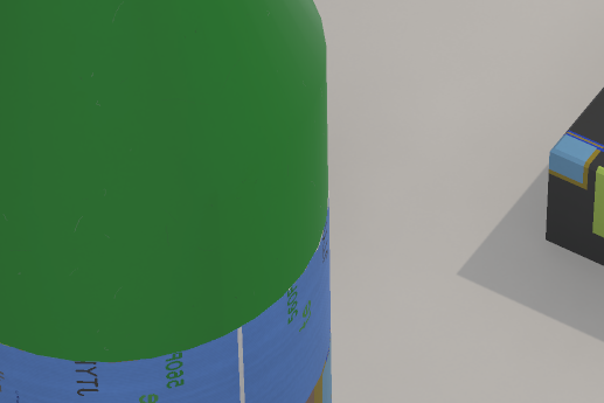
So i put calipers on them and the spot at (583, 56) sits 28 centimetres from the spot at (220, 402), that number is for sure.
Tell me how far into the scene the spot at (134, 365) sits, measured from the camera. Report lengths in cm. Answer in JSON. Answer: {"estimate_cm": 67.7}
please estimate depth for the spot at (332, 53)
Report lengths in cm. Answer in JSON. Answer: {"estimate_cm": 95.2}
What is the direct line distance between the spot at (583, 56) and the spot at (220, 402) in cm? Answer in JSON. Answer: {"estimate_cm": 28}
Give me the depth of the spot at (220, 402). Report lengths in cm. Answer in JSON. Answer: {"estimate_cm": 69.2}
